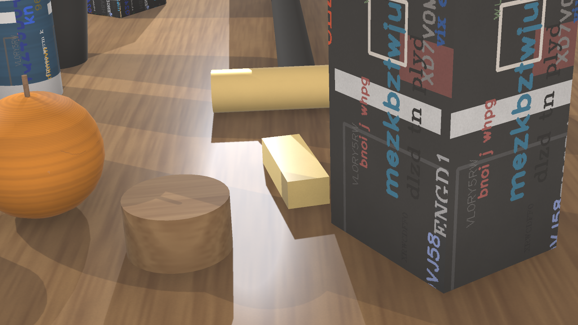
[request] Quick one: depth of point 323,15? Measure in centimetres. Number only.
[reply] 79
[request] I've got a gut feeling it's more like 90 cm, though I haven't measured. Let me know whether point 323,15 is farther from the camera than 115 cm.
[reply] Nope.
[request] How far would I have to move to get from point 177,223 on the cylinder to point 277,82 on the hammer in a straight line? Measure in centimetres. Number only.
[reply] 20
